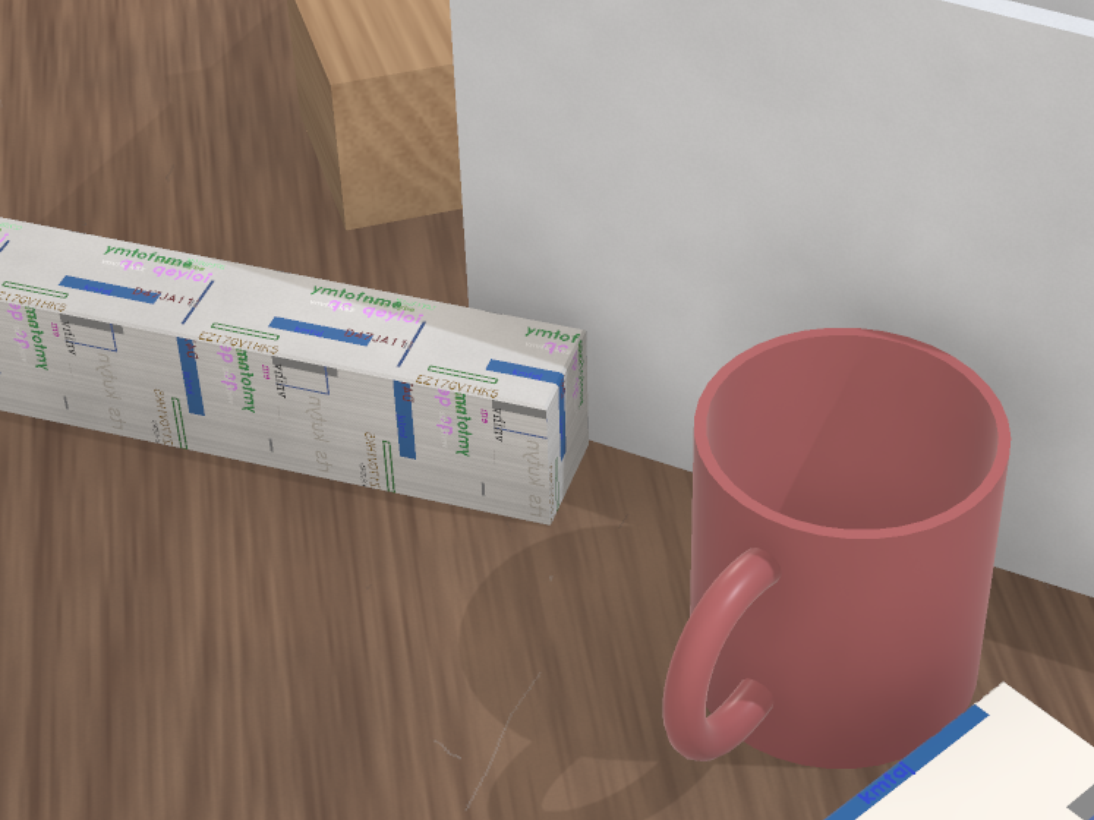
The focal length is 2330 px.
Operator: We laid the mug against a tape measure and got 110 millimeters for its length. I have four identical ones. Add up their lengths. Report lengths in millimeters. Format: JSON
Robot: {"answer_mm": 440}
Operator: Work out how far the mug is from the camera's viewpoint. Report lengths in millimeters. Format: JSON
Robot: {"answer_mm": 543}
